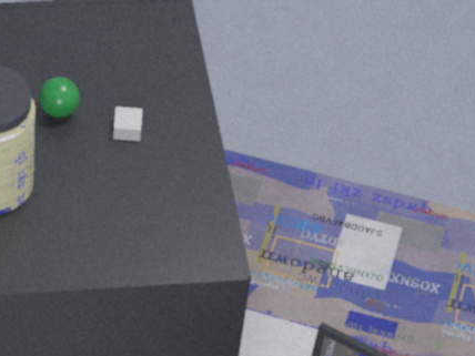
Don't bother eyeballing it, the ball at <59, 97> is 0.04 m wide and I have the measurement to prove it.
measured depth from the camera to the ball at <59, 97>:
2.03 m
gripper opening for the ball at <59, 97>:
0.04 m
